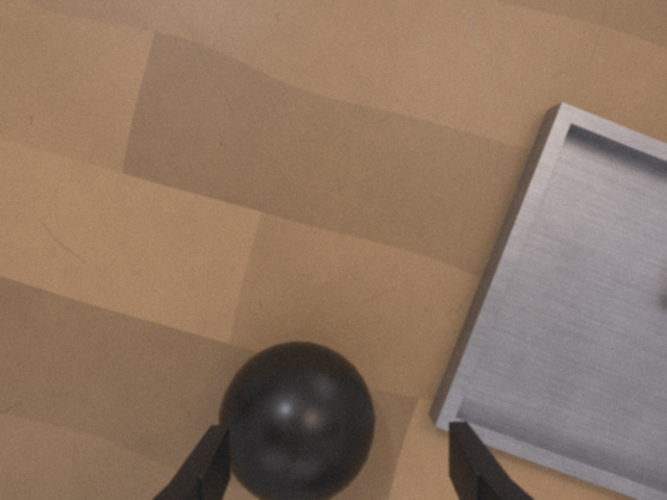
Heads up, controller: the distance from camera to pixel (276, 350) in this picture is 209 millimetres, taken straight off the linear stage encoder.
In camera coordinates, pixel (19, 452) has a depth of 250 millimetres.
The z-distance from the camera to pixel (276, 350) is 209 millimetres.
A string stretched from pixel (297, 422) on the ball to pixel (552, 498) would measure 170 millimetres.
